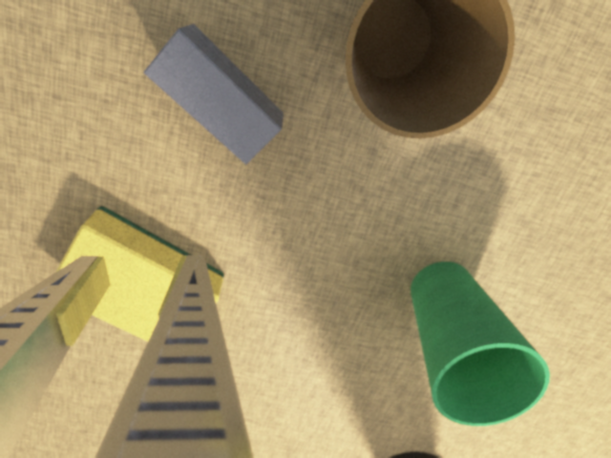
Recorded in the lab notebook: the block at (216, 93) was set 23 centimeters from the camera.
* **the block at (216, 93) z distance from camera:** 23 centimeters.
